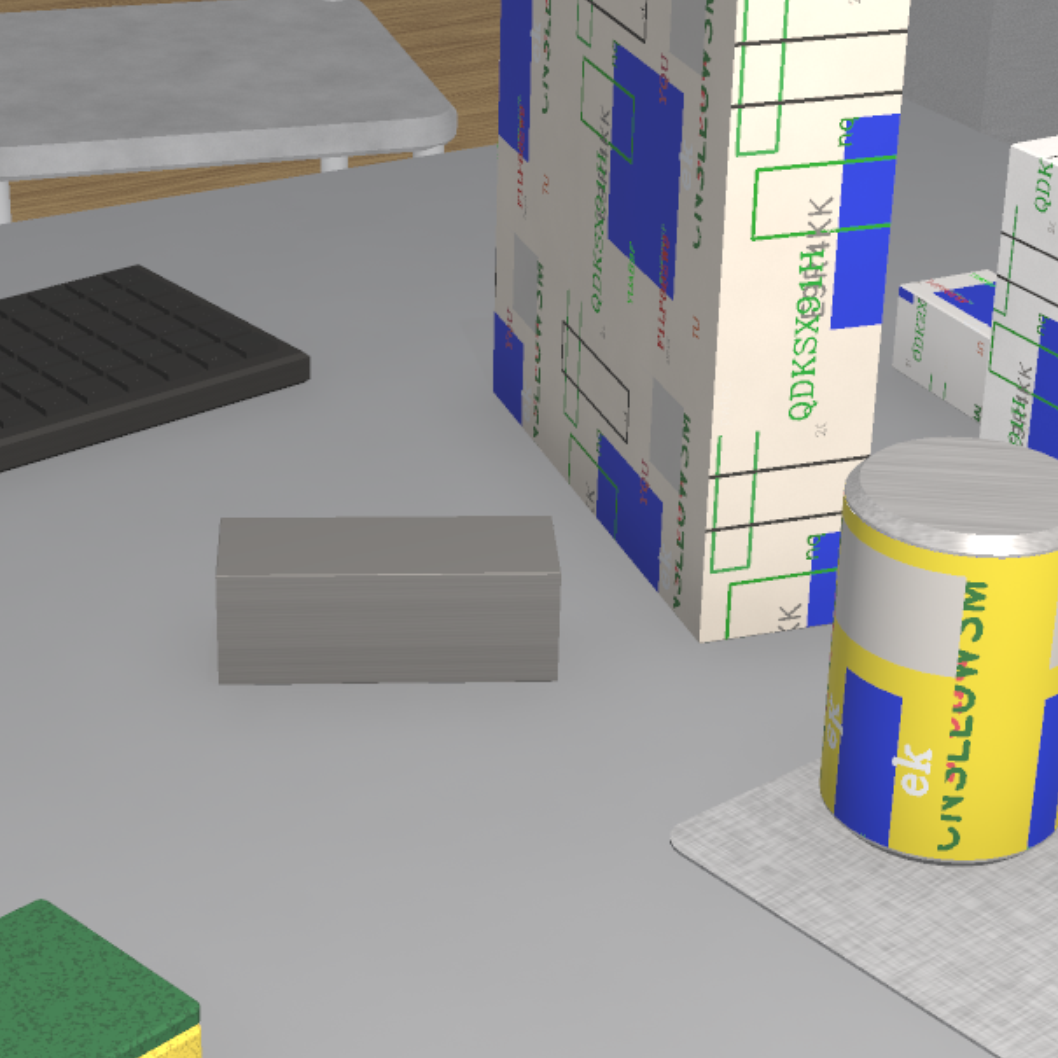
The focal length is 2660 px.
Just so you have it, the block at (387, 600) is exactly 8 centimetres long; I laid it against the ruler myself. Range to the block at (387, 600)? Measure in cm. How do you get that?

True size = 8.0 cm, as given
Edges: (217, 601), (558, 598)
Size in pixels = sqrt((558 - 217)**2 + (601 - 598)**2) = 341 px
Distance from the camera = focal length * true size / size in pixels = 2660 * 8.0 / 341 = 62.4 cm
